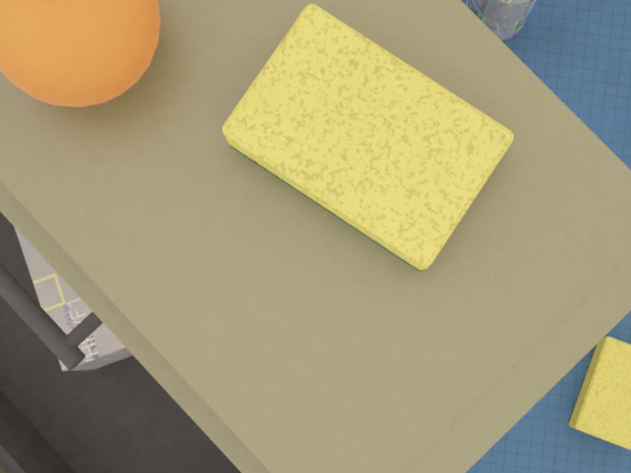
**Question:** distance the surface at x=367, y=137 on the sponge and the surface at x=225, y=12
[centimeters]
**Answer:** 9 centimetres

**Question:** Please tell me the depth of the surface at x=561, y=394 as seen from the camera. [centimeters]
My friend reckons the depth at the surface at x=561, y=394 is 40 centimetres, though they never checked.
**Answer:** 106 centimetres

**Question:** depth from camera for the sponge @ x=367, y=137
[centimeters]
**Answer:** 42 centimetres

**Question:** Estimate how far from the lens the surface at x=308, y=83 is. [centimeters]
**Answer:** 43 centimetres

